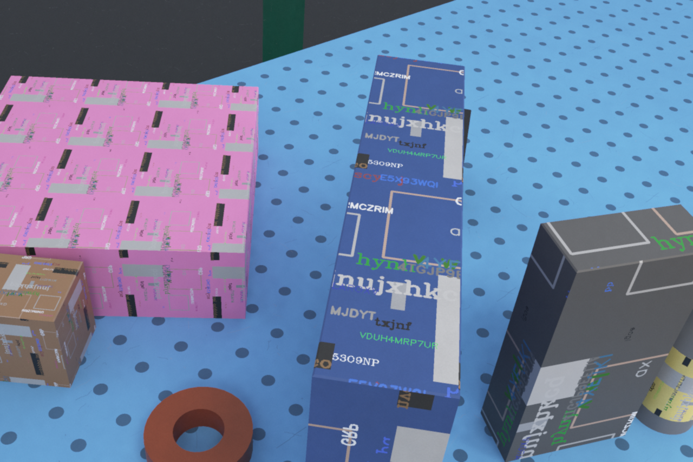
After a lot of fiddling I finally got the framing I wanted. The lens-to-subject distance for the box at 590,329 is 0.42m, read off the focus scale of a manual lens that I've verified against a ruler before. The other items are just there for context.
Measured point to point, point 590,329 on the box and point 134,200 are 0.33m apart.
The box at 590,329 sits 0.42m from the camera.
